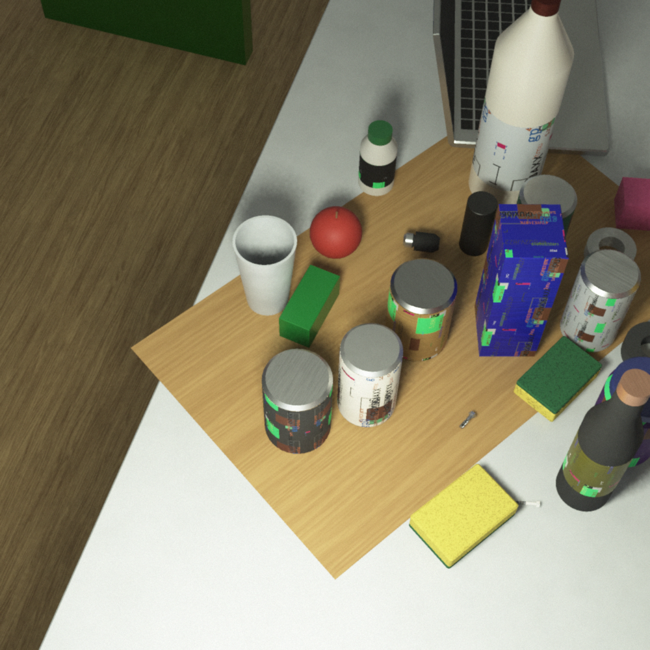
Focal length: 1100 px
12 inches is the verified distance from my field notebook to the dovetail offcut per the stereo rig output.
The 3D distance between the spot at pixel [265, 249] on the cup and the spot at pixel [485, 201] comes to 10.5 inches.
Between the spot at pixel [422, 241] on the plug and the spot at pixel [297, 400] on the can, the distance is 12.6 inches.
